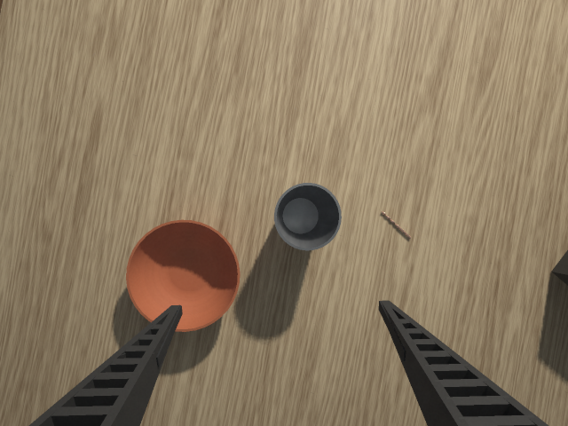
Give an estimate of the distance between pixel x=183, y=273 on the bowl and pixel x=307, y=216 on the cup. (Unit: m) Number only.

0.188

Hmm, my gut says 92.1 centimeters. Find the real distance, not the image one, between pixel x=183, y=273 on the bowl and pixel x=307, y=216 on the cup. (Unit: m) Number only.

0.188

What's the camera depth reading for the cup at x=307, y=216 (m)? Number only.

0.479

